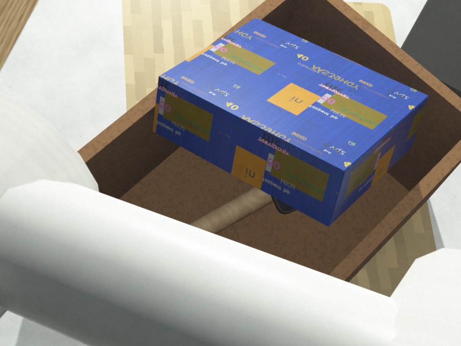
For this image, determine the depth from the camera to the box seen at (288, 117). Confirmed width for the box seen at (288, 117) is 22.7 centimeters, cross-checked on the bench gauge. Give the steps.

True span = 22.7 cm (your figure)
Opposite edges: (172, 67), (391, 166)
Span in pixels = sqrt((391 - 172)**2 + (166 - 67)**2) = 240 px
Focal length ~ 930 px
Distance from the camera = focal length * true span / span in pixels = 930 * 22.7 / 240 = 88.0 cm
